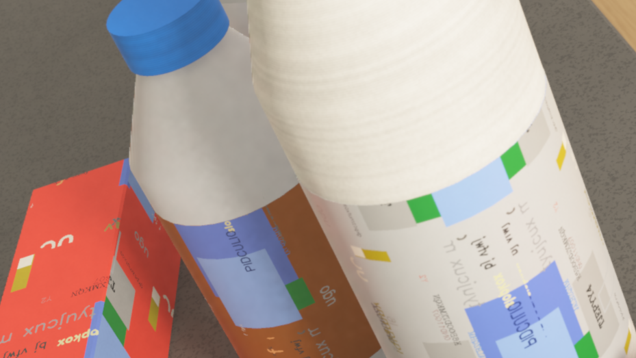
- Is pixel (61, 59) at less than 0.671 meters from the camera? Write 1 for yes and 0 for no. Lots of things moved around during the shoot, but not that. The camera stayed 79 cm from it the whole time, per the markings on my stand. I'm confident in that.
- 0
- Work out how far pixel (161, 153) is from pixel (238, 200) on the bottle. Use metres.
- 0.028 meters
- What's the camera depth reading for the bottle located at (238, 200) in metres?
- 0.42 meters
